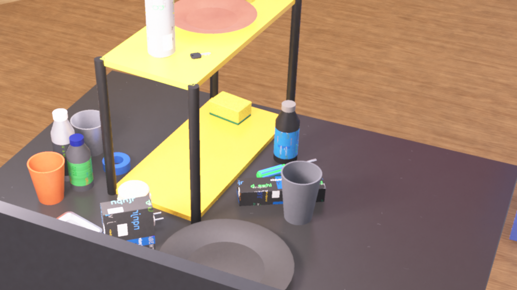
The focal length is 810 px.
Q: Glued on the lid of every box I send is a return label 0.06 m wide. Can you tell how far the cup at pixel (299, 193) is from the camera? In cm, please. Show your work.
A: Physical size ≈ 6.7 cm
Edges: (282, 193), (317, 193)
Size in the image = 317 − 282 = 35 px
Distance = focal length × physical size ÷ size in the image = 810 × 6.7 ÷ 35 = 155.1 cm
